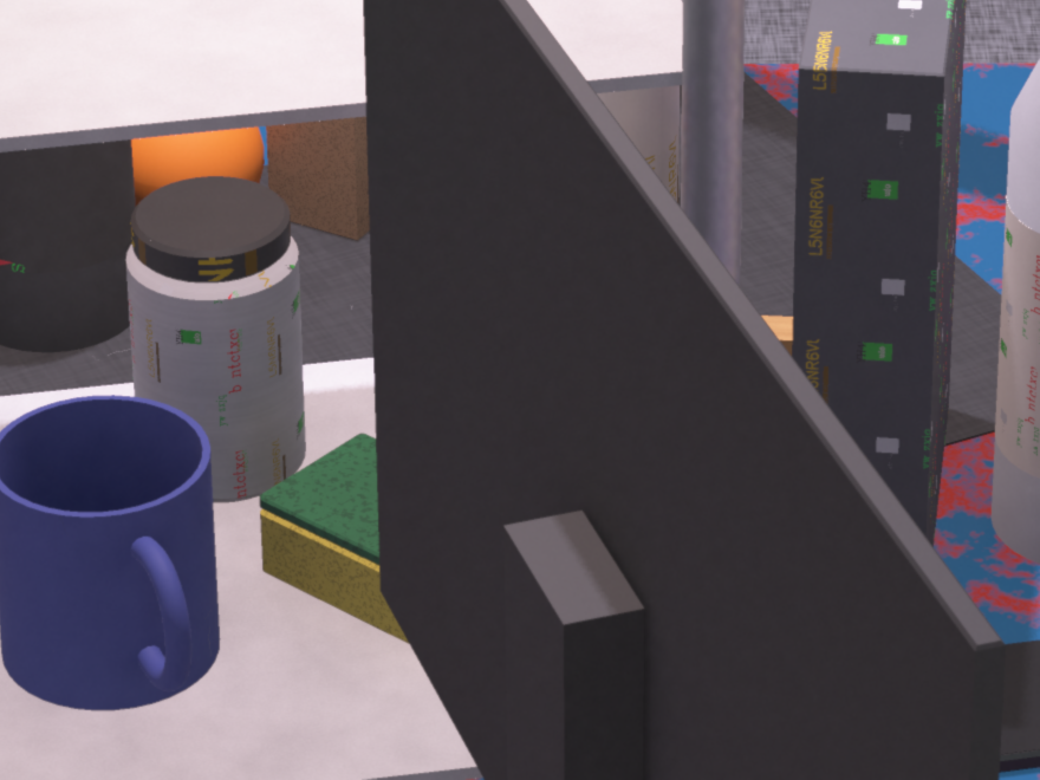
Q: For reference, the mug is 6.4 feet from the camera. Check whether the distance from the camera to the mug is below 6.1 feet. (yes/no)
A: no
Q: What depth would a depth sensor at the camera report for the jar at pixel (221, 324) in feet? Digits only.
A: 6.8
